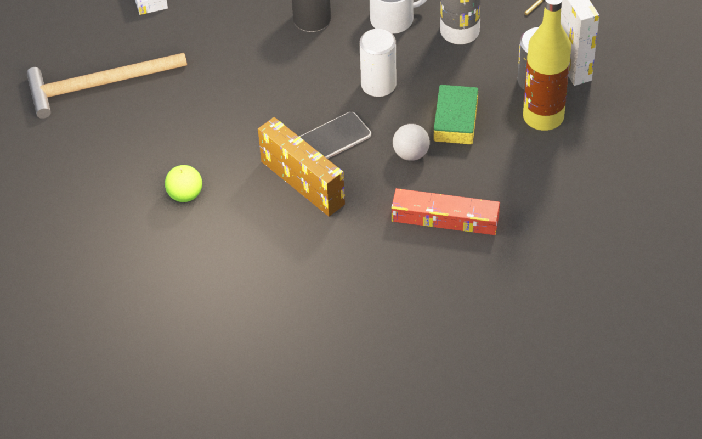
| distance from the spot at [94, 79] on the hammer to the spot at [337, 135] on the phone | 1.6 feet |
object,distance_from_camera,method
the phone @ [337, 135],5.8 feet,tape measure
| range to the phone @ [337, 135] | 5.8 feet |
